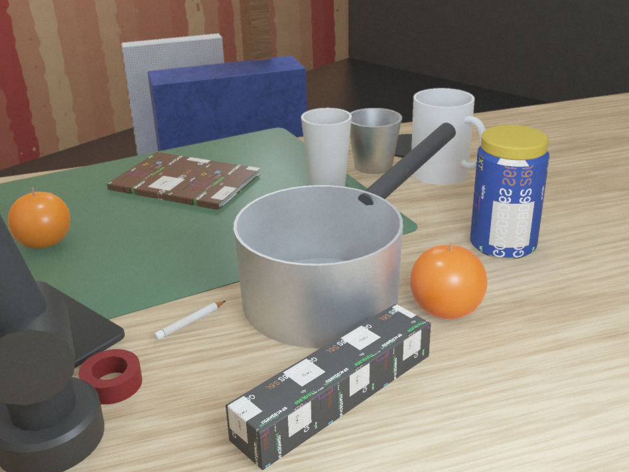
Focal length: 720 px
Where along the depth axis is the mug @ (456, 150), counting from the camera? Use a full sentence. The z-distance from the camera to the mug @ (456, 150) is 996 mm.
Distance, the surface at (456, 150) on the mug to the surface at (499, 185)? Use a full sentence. Measured point to point, the surface at (456, 150) on the mug and the surface at (499, 185) are 213 mm apart.
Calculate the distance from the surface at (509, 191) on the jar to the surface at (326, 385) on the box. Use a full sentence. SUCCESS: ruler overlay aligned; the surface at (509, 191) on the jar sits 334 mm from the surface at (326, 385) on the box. Taking depth into account, the surface at (509, 191) on the jar and the surface at (326, 385) on the box are 334 mm apart.
